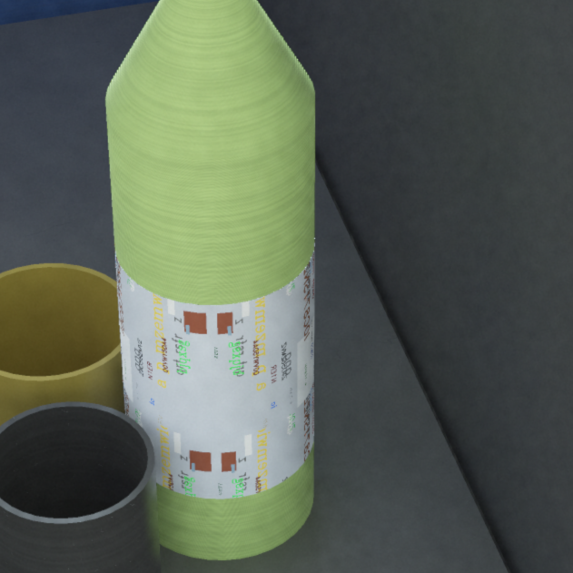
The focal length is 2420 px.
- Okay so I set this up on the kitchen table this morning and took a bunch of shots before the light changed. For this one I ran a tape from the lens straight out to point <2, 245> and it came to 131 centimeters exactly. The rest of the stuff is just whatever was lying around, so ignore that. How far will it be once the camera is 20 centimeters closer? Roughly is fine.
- 111 centimeters.
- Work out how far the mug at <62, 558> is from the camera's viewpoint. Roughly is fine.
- 105 centimeters.
